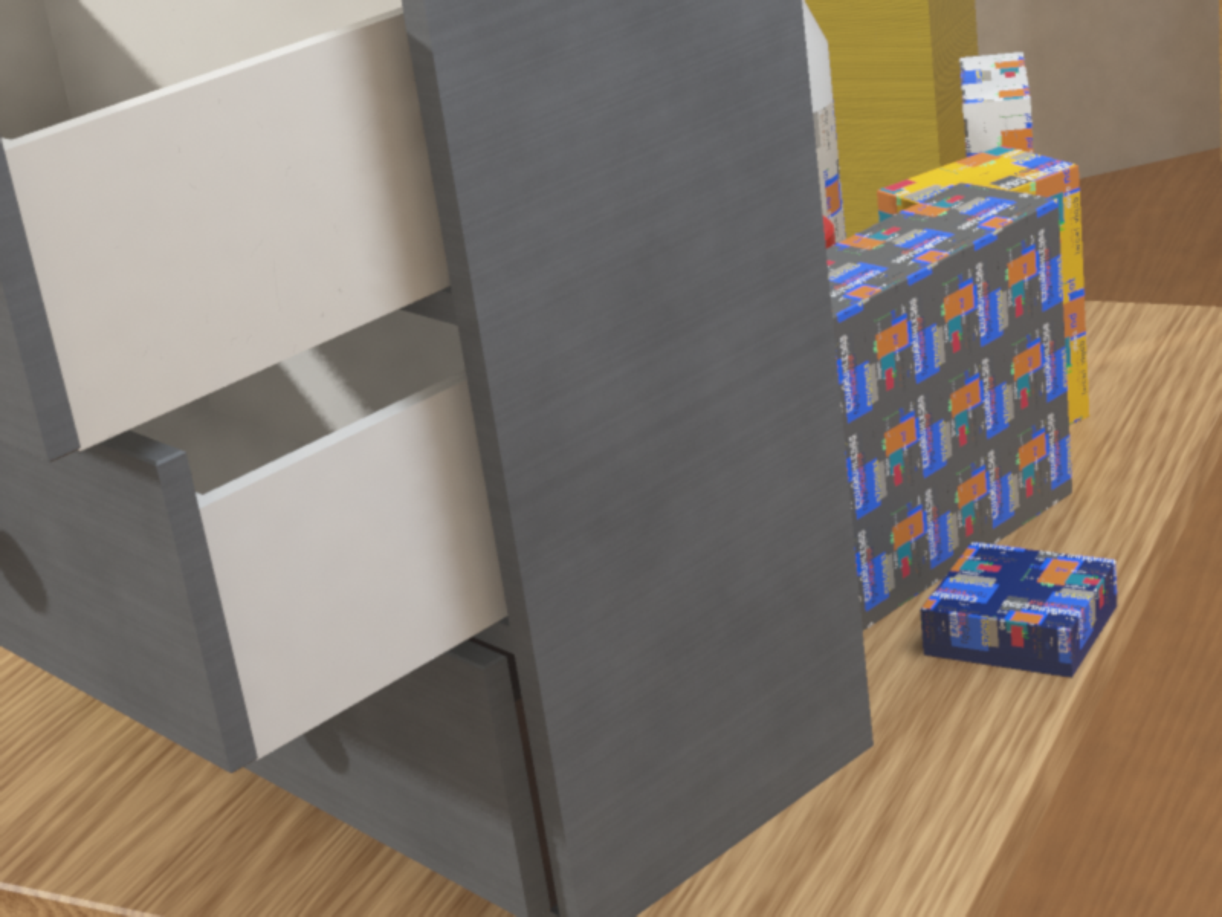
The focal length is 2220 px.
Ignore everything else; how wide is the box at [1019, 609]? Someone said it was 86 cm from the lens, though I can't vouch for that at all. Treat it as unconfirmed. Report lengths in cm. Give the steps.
Distance ≈ 107.7 cm
Edges: (931, 596), (1106, 621)
Apparent size = √((1106 − 931)² + (621 − 596)²) = 177 px
Actual size = distance × apparent size / focal length = 107.7 × 177 / 2220 = 8.6 cm
